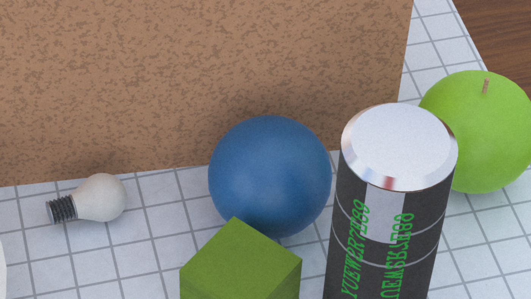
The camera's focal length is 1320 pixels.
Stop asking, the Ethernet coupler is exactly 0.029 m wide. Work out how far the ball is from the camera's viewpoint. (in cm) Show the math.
Physical size ≈ 6.5 cm
Edges: (212, 152), (328, 197)
Size in pixels = √((328 - 212)² + (197 - 152)²) = 124 px
Depth = focal length · physical size / size in pixels = 1320 · 6.5 / 124 = 69.2 cm
